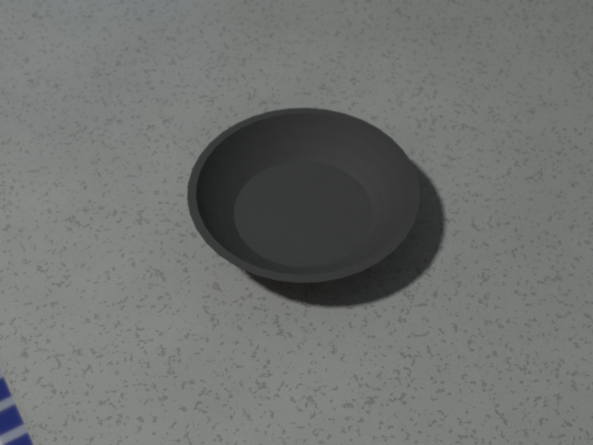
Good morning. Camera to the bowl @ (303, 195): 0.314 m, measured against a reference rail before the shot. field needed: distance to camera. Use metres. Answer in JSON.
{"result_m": 0.314}

